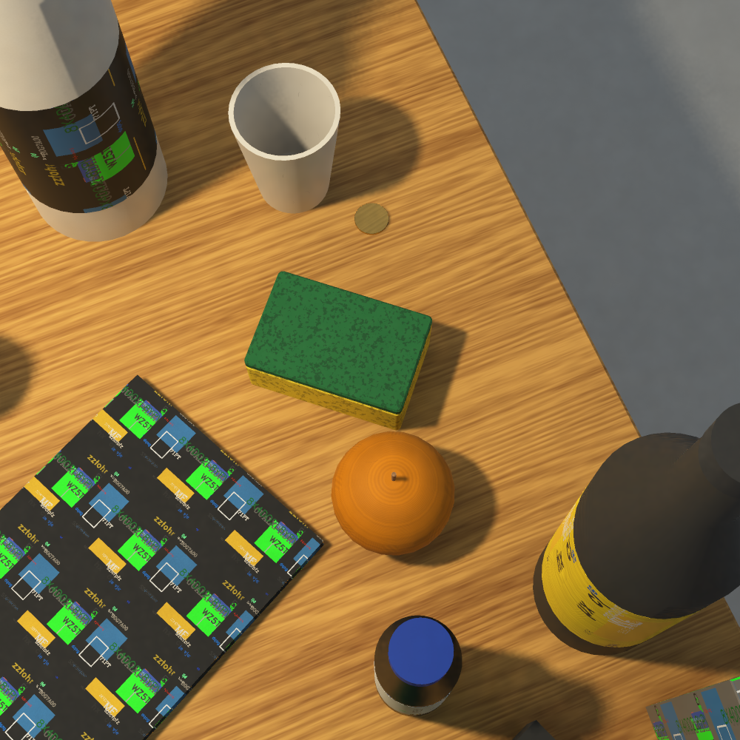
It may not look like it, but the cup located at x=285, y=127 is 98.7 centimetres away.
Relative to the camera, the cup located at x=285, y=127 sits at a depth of 98.7 centimetres.
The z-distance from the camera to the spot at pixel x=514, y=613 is 89.2 centimetres.
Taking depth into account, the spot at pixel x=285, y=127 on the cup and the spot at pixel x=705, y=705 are 55.5 centimetres apart.
